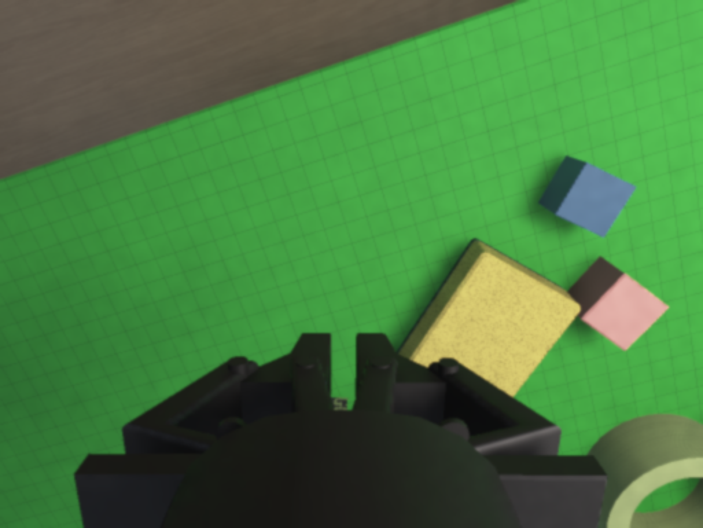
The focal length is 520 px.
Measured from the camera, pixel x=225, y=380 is 4.3 inches away.
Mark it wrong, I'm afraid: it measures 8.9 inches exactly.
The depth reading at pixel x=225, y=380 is 8.9 inches.
